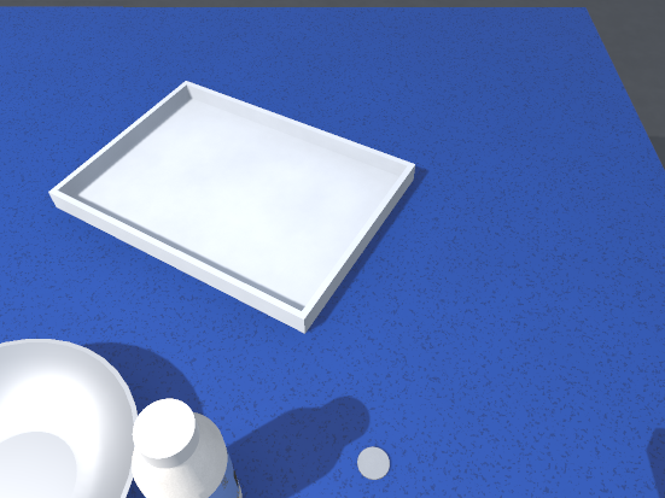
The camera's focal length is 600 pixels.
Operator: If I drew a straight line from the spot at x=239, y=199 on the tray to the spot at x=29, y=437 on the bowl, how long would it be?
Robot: I get 25.2 cm.
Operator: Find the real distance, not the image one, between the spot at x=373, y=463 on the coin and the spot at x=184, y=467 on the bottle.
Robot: I get 14.2 cm.
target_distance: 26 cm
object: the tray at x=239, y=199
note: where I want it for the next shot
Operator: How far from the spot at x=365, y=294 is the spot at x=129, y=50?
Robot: approx 44.5 cm
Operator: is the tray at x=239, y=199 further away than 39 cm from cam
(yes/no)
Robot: yes
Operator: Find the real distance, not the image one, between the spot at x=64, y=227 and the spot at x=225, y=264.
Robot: Close to 15.5 cm.
